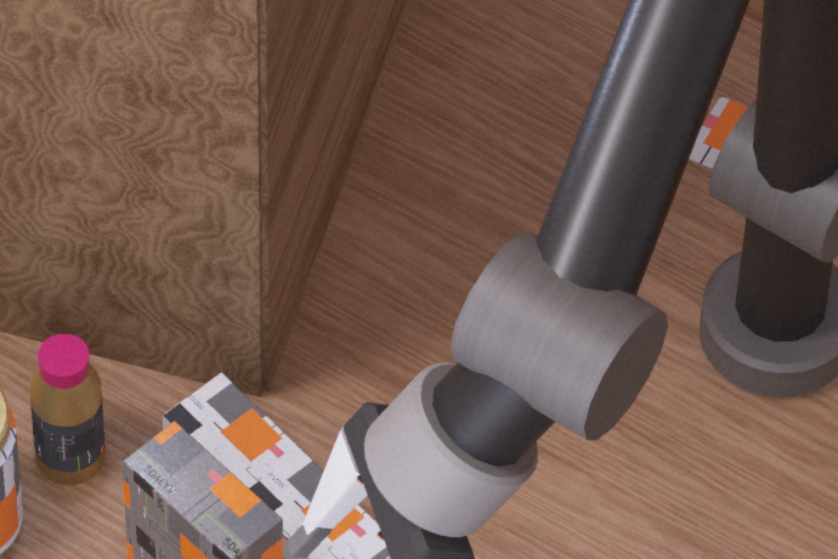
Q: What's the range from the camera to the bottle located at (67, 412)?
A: About 2.91 meters
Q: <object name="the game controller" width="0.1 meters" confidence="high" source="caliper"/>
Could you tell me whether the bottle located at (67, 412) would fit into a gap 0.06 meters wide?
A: Yes
